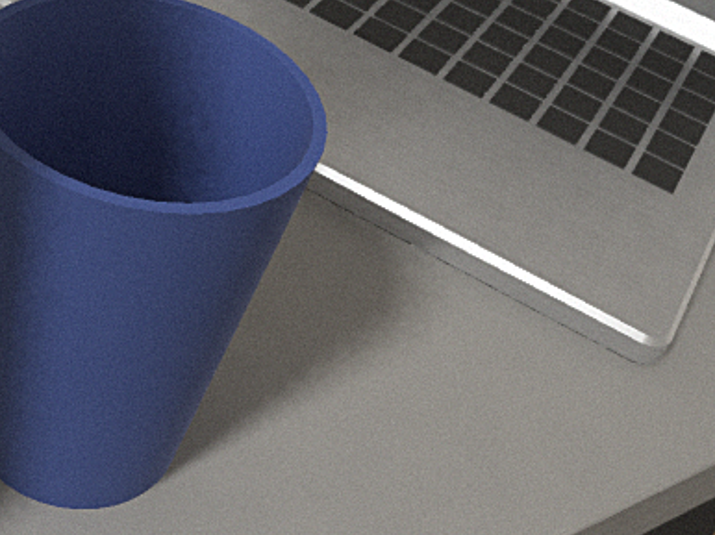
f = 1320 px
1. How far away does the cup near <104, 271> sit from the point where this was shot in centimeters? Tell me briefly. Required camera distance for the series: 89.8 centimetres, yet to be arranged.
Maybe 25.4 centimetres.
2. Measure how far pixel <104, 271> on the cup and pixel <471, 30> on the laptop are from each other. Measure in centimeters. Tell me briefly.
About 29.7 centimetres.
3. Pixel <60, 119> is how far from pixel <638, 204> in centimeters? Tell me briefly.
They're about 23.1 centimetres apart.
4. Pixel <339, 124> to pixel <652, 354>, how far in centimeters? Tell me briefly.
Around 12.8 centimetres, point to point.
